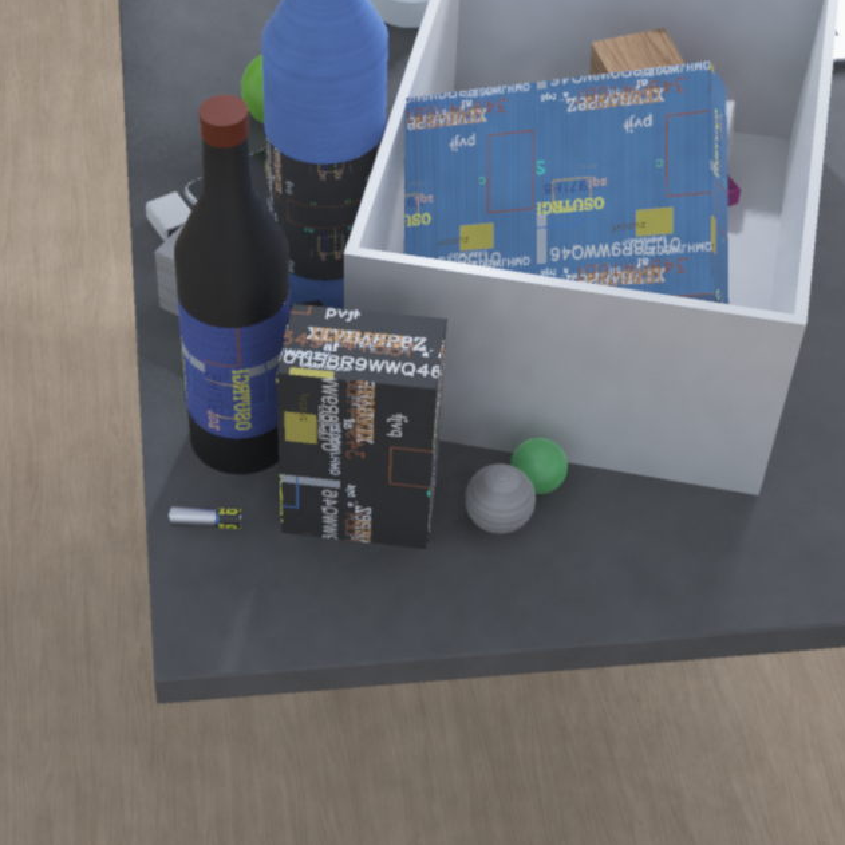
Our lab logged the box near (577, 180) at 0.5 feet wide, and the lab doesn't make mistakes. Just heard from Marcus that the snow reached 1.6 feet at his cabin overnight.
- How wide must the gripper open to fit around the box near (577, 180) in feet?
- 0.5 feet
